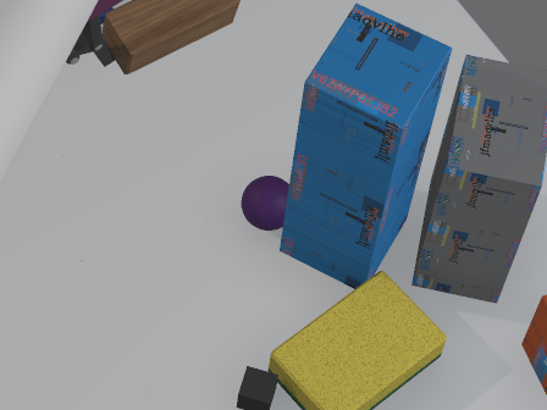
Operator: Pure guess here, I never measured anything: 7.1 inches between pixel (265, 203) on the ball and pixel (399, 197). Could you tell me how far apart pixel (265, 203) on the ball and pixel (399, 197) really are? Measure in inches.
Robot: Around 4.1 inches.
